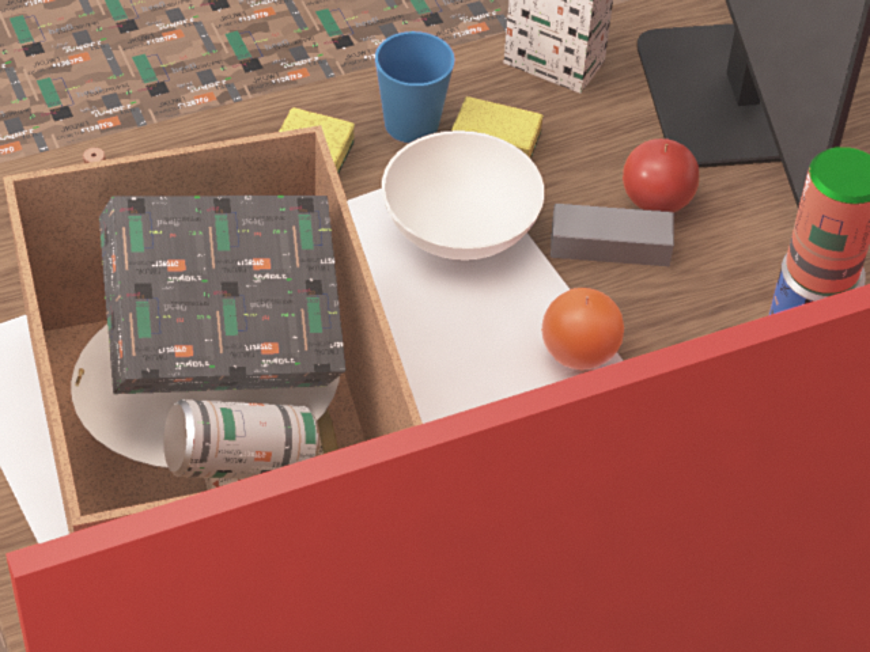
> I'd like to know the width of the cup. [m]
0.07 m.
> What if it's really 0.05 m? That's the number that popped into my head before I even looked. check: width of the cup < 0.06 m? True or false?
False.
